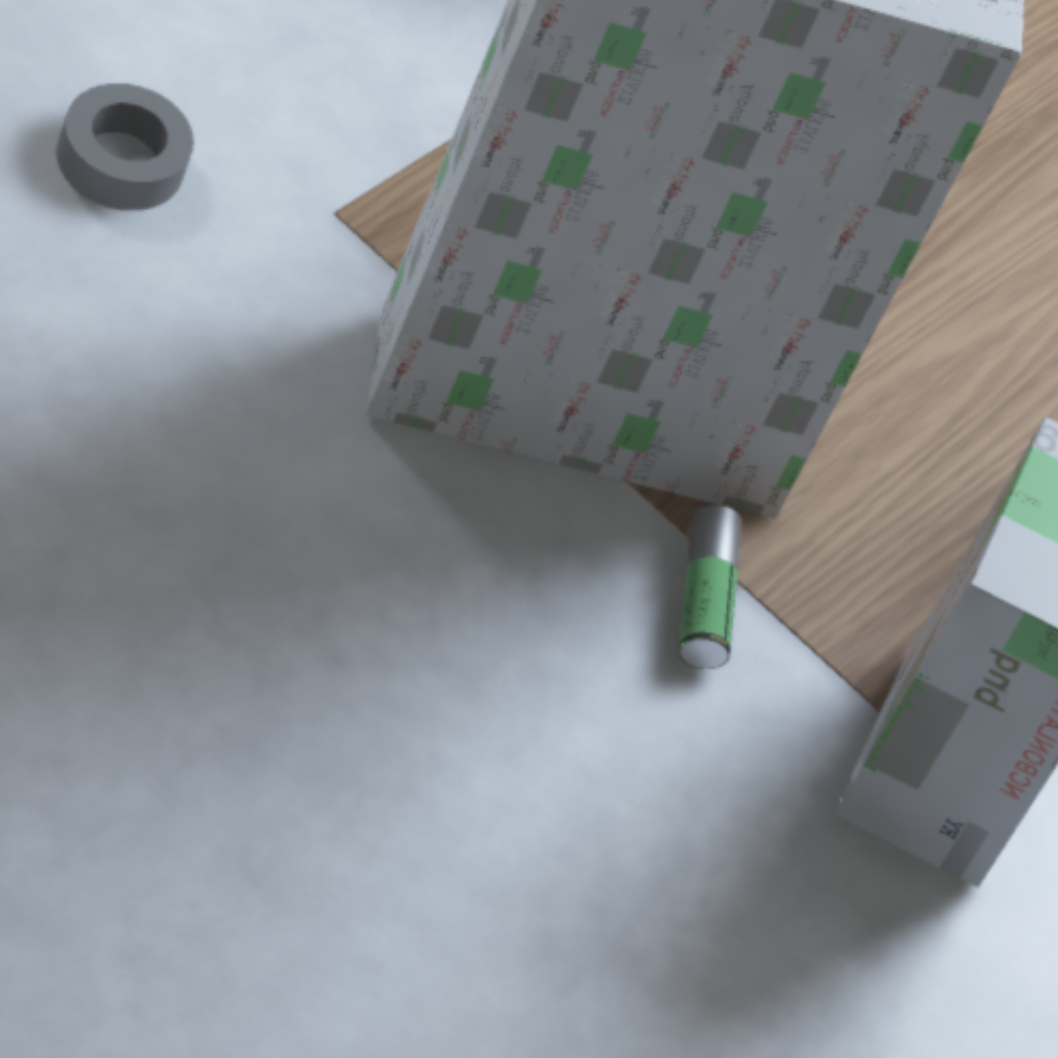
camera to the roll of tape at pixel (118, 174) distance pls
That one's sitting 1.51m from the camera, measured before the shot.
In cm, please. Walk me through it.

Distance from the camera = 151.0 cm (from the question)
There's nothing to calculate: the depth is 151.0 cm.
